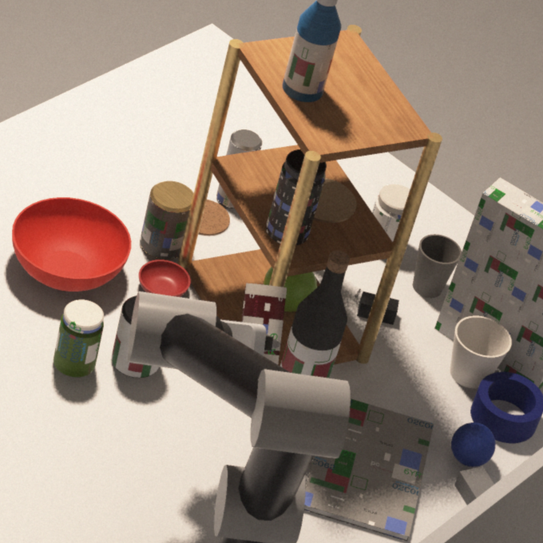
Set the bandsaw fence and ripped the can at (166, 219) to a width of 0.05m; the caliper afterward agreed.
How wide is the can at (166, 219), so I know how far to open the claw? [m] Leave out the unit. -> 0.05
